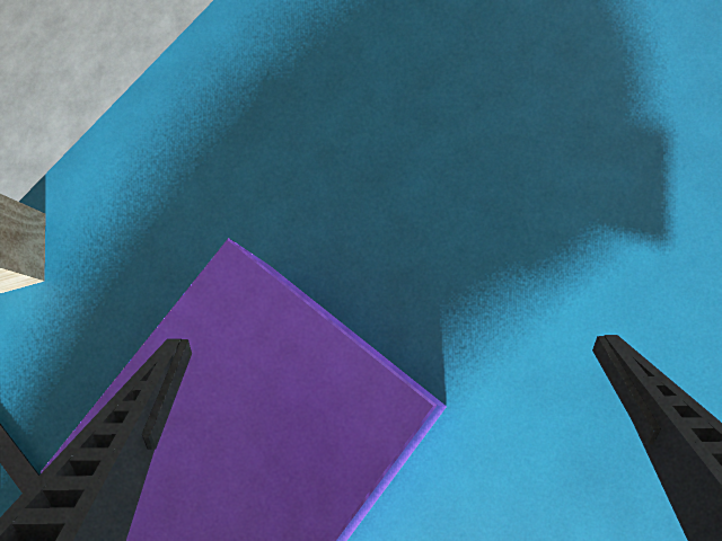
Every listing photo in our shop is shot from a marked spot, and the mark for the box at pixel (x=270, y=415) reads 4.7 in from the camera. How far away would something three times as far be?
14.1 in
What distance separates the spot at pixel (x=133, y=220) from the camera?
7.1 in
